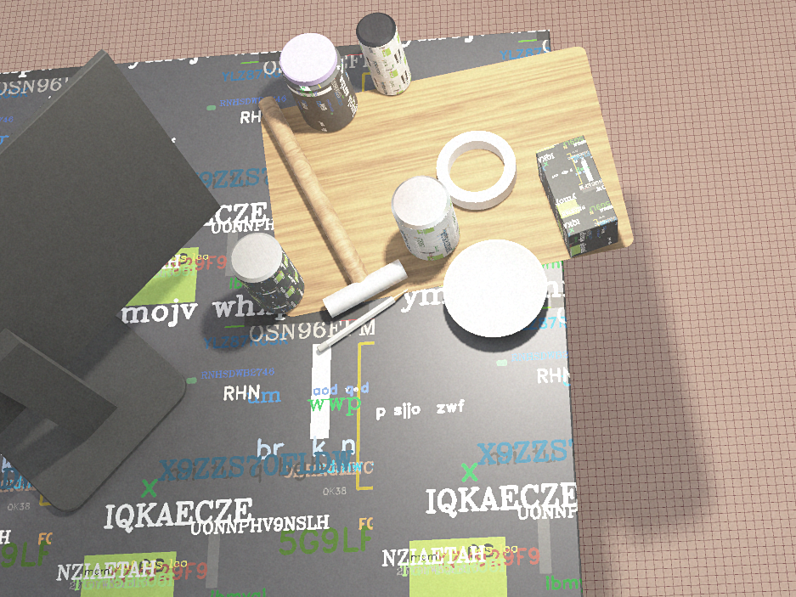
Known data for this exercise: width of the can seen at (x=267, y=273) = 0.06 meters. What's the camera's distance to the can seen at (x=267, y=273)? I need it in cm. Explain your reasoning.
Physical size ≈ 6.0 cm (your figure)
Edges: (245, 287), (289, 258)
Size in pixels = √((289 − 245)² + (287 − 258)²) = 53 px
Focal length ≈ 1180 px
Distance = focal length × physical size ÷ size in pixels = 1180 × 6.0 ÷ 53 = 133.6 cm
